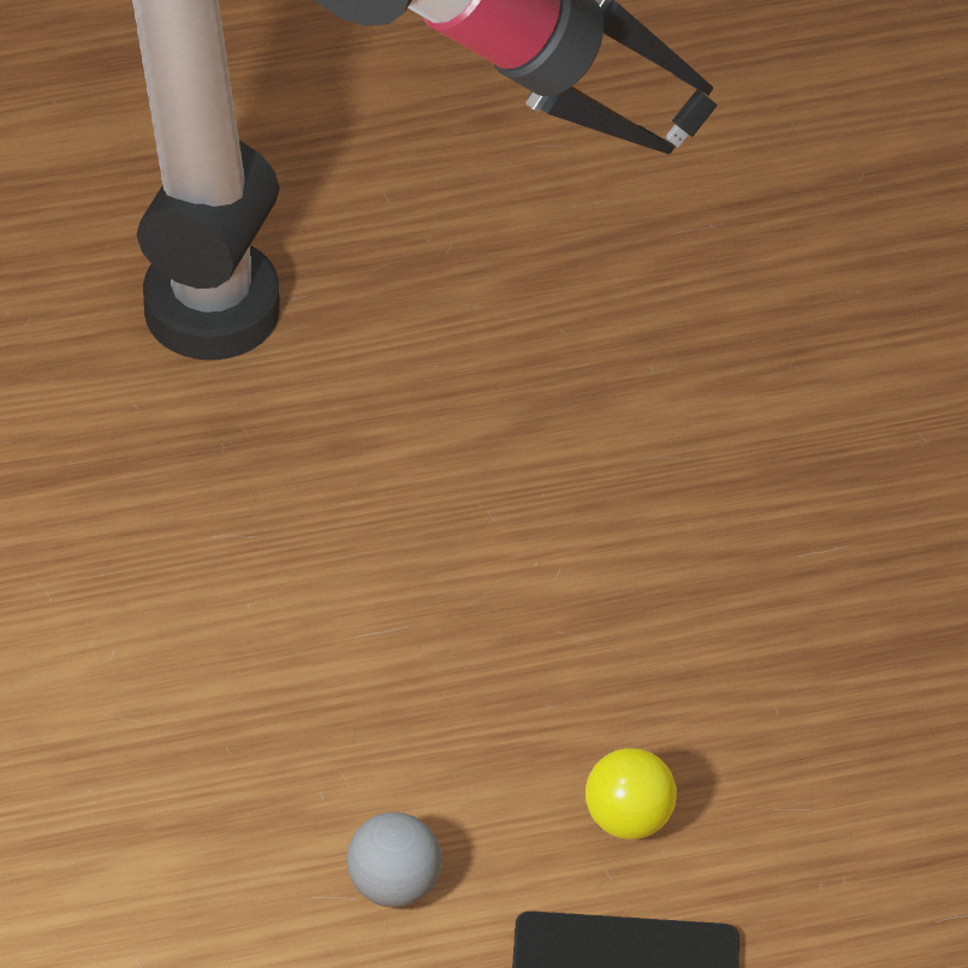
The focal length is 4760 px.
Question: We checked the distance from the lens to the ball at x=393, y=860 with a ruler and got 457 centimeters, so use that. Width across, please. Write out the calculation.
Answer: Distance from the camera = 457.0 cm (as stated)
Edges: (348, 859), (440, 859)
Apparent size = 440 - 348 = 92 px
Real size = distance from the camera · apparent size / focal length = 457.0 · 92 / 4760 = 8.8 cm
